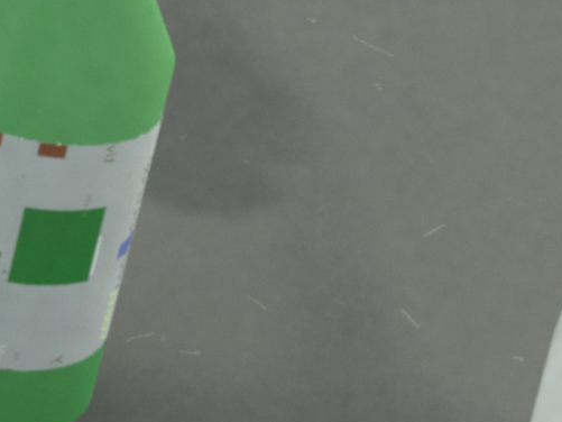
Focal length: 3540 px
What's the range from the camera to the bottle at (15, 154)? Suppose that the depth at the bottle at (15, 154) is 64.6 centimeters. 64.6 centimeters.
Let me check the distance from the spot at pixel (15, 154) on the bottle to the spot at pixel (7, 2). 2.8 centimeters.
